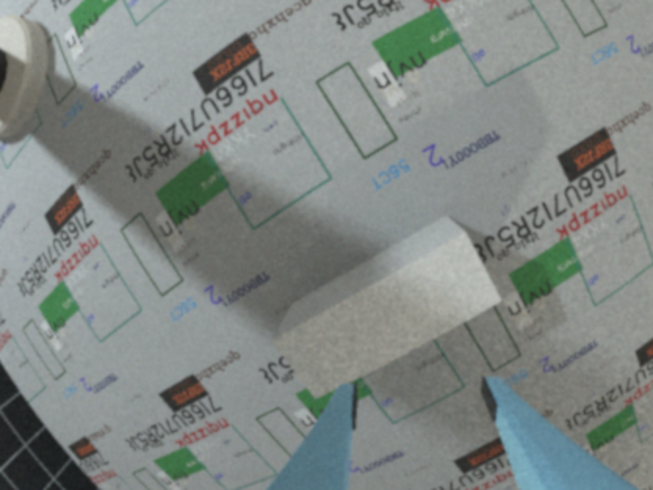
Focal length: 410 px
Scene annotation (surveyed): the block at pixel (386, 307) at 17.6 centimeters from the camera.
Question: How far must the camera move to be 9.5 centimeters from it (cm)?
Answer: 8.1 centimeters

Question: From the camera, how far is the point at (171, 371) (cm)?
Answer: approximately 25.7 centimeters

